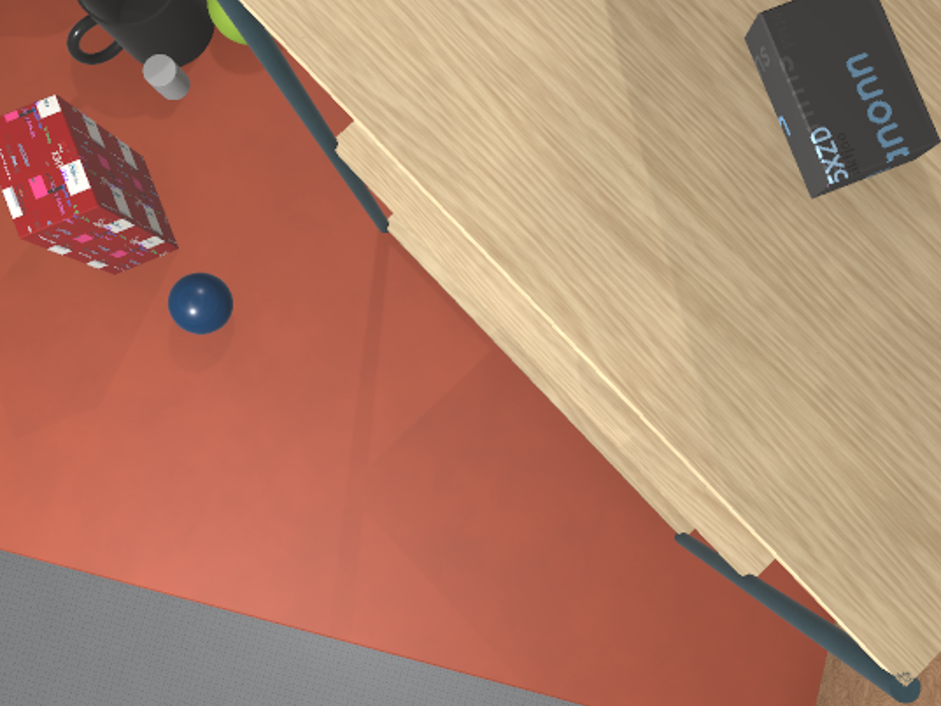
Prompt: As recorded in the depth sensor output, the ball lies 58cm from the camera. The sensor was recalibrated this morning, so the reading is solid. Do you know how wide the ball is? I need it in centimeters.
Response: 3.9 centimetres

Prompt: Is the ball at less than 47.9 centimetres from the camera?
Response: no

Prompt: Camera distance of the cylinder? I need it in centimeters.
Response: That's 60.6 centimetres.

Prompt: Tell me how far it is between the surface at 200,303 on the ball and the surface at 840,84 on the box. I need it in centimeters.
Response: I get 44.2 centimetres.

